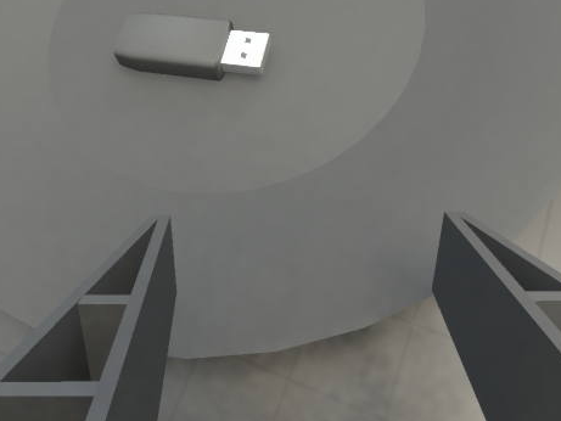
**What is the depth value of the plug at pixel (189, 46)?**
About 15.8 centimetres.

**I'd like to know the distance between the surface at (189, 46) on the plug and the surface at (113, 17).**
About 3.9 centimetres.

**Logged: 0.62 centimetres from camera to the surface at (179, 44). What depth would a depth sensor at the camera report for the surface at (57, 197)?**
About 14.8 centimetres.

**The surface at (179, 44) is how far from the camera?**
That 0.62 centimetres doesn't fit this picture. I'd estimate 15.9 centimetres.

